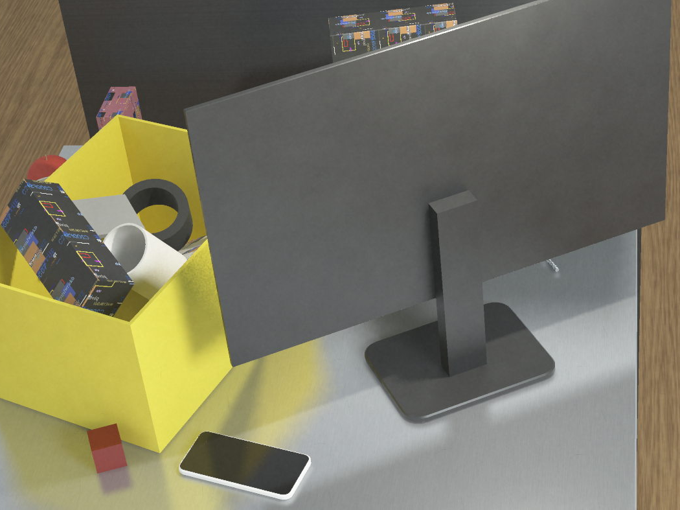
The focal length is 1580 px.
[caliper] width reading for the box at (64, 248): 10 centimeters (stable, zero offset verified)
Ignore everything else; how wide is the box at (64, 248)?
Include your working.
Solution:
Real size: about 10.0 cm (your figure)
No estimate is needed, so the answer is 10.0 cm.
